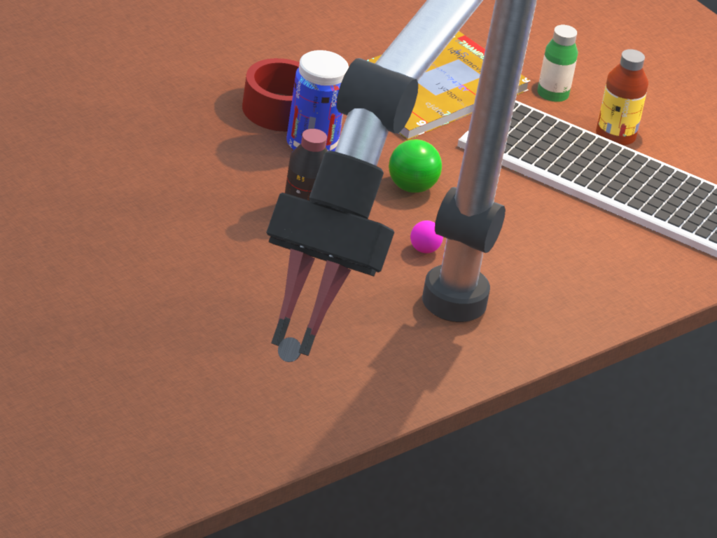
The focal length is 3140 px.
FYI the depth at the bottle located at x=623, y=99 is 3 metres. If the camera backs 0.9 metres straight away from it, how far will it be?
3.9 metres

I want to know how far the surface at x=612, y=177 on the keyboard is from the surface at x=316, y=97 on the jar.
0.3 metres

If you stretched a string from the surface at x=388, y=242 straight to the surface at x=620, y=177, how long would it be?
0.6 metres

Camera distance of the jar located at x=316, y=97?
2.9 metres

